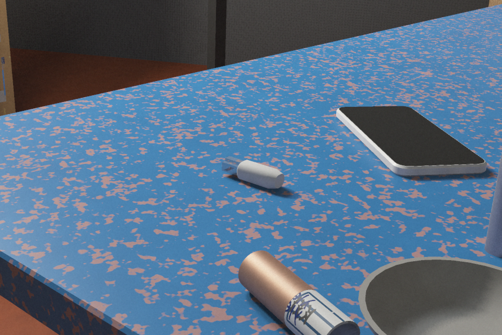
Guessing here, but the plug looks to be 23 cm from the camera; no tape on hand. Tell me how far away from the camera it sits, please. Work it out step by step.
Real span ≈ 1.4 cm
Opposite edges: (249, 182), (255, 163)
Span in the image = sqrt((255 - 249)^2 + (182 - 163)^2) = 20 px
Focal length ≈ 680 px
Distance = focal length * real span / span in the image = 680 * 1.4 / 20 = 47.6 cm
